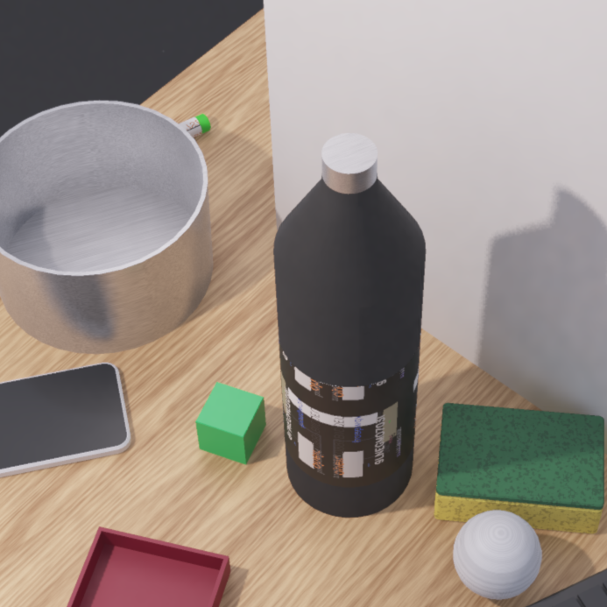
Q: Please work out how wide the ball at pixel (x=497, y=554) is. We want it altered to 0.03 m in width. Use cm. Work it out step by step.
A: Depth ≈ 96.3 cm
Opposite edges: (454, 554), (540, 554)
Span in pixels = 540 - 454 = 86 px
Focal length ≈ 1520 px
Real span = depth * span in pixels / focal length = 96.3 * 86 / 1520 = 5.4 cm
